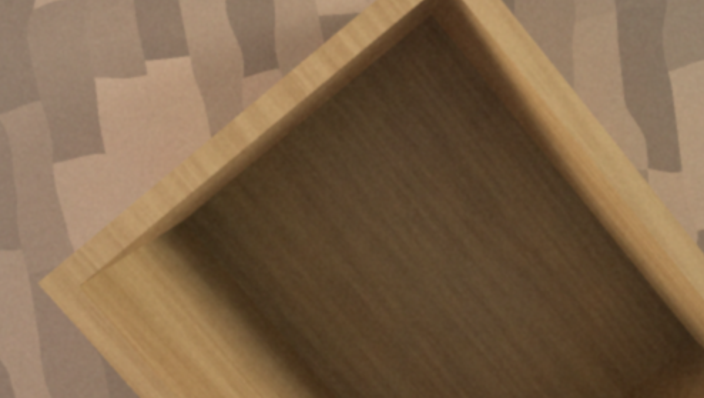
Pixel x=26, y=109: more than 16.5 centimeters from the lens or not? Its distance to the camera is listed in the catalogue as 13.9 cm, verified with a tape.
nope
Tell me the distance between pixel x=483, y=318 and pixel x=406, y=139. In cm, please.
around 3.7 centimeters
